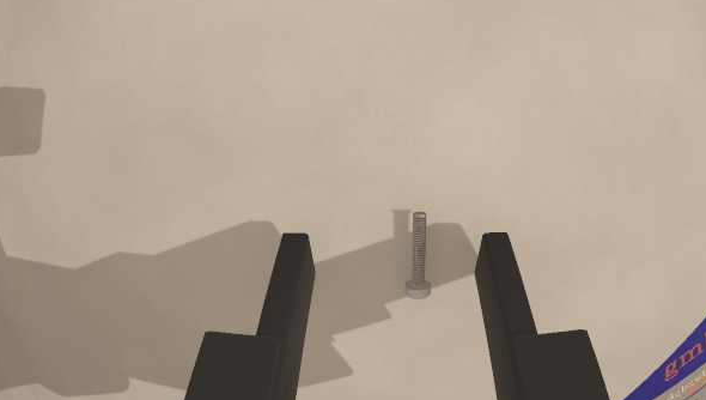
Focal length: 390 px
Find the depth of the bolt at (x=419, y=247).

0.108 m.

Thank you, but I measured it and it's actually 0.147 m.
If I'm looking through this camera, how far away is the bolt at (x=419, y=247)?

0.147 m.

